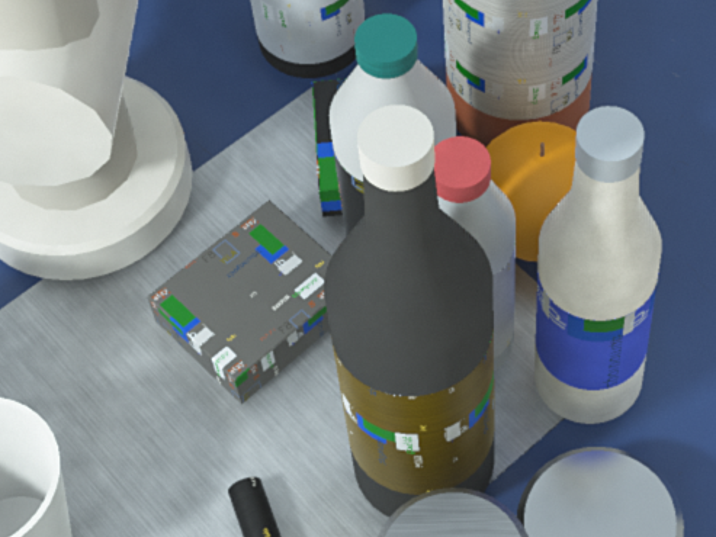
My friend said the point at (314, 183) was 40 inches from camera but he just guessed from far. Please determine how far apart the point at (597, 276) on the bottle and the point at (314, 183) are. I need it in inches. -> 10.5
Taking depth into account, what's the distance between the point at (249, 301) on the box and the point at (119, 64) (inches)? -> 5.9
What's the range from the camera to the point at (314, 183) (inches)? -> 40.3
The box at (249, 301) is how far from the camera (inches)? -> 37.5
